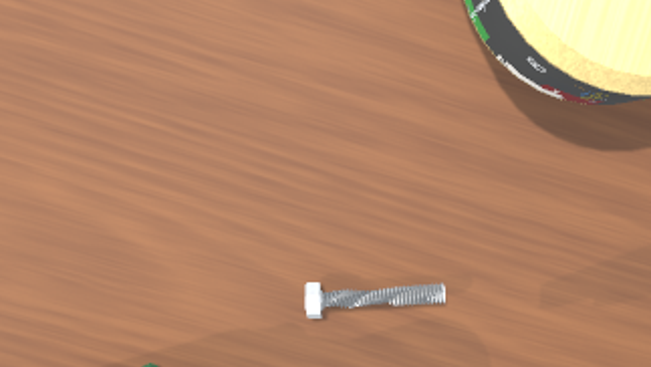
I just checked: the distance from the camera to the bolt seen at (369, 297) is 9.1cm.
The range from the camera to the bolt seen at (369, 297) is 9.1cm.
